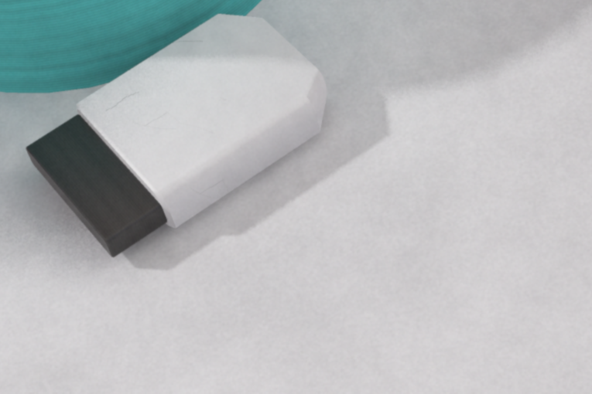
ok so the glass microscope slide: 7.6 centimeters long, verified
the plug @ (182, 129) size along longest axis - 5.1 centimeters.
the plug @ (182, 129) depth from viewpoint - 33.9 centimeters.
